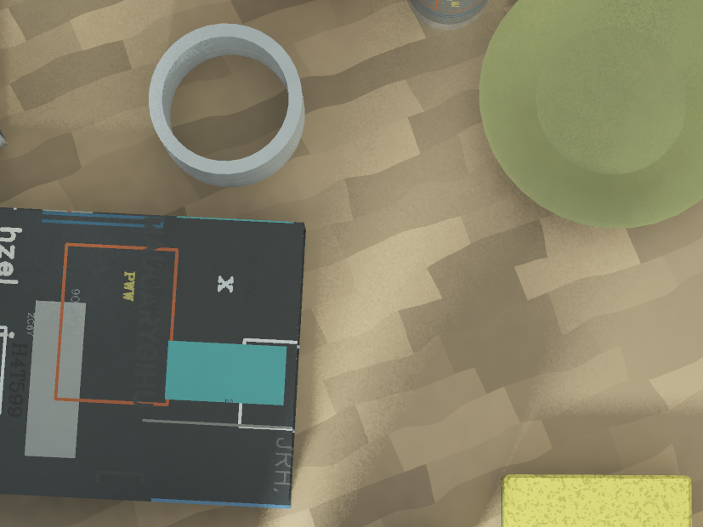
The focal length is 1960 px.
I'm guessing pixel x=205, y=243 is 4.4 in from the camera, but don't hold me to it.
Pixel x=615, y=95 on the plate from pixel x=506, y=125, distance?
About 2.8 in.
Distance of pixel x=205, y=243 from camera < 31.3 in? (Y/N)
N.
